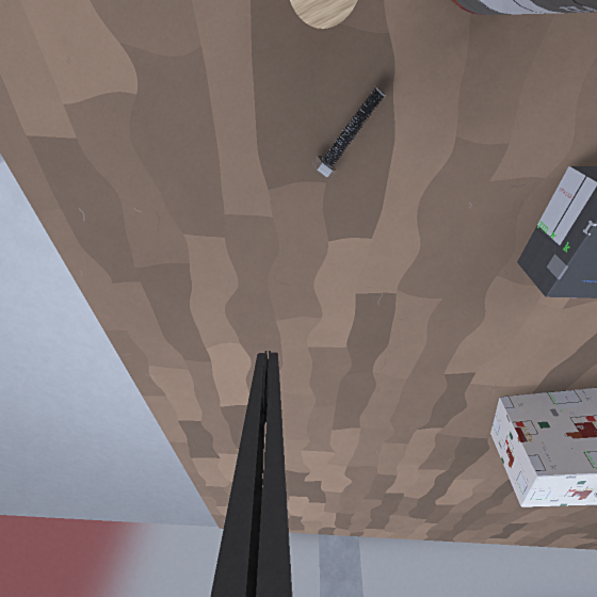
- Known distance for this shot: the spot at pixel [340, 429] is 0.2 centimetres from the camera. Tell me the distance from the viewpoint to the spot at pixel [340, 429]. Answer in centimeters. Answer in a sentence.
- I think there's been a mix-up: it looks like 40 centimetres, not 0.2 centimetres.
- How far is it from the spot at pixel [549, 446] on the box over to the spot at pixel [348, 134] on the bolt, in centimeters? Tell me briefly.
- Looks like 33 centimetres.
